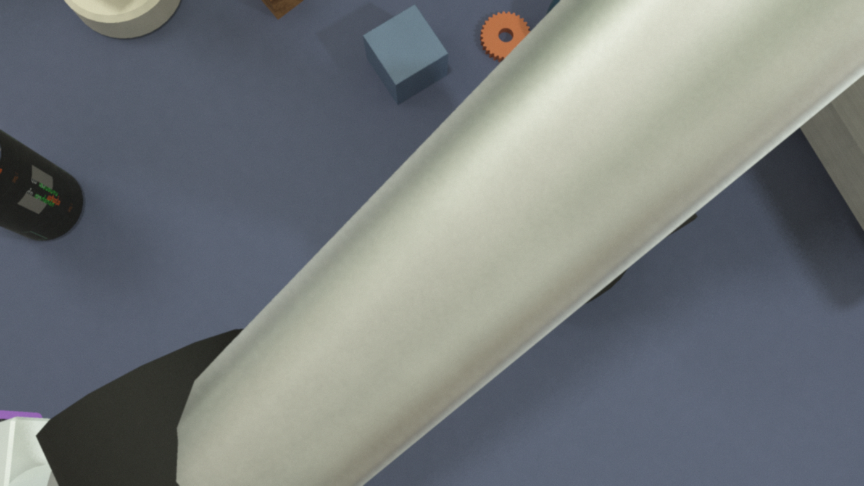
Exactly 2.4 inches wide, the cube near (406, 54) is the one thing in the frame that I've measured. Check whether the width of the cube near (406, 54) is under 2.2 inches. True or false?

false

